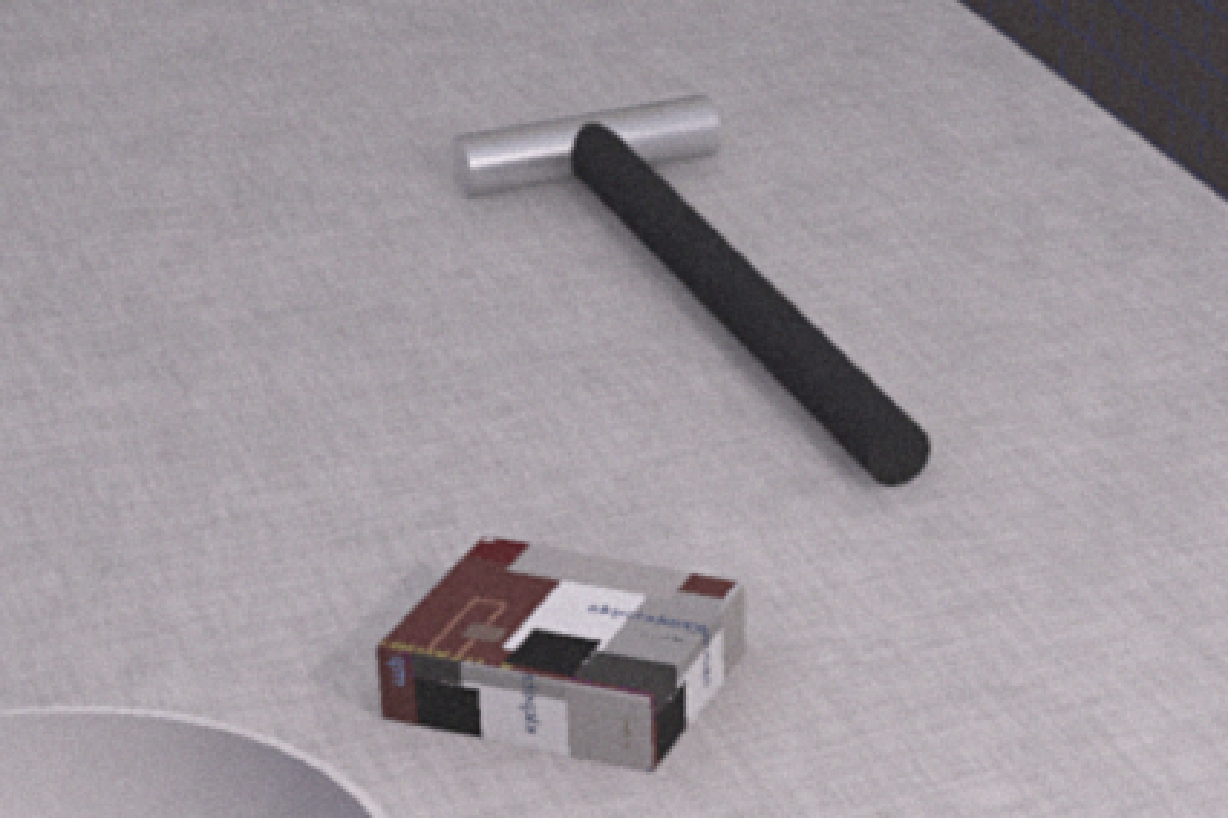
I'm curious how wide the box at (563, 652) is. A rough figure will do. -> It's about 10 centimetres across.
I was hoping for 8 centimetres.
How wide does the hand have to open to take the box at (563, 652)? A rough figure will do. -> It measures about 10 centimetres.
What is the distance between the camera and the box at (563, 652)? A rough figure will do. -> The camera is 95 centimetres from the box at (563, 652).
